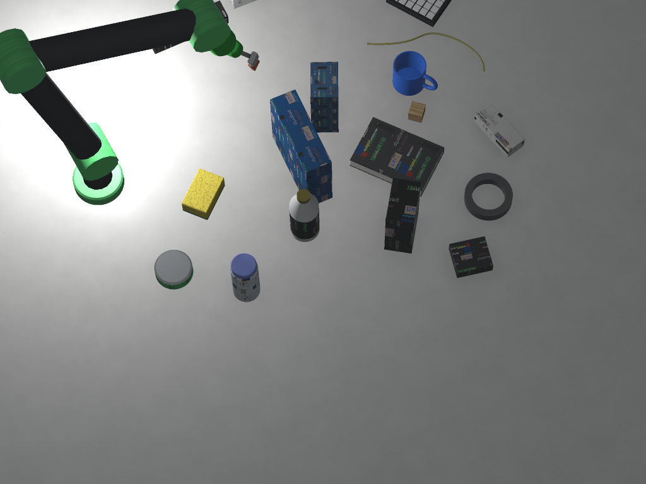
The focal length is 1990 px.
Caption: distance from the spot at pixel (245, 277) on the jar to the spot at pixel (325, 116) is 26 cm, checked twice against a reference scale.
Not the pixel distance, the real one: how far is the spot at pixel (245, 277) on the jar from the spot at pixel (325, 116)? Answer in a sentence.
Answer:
I get 26 cm.
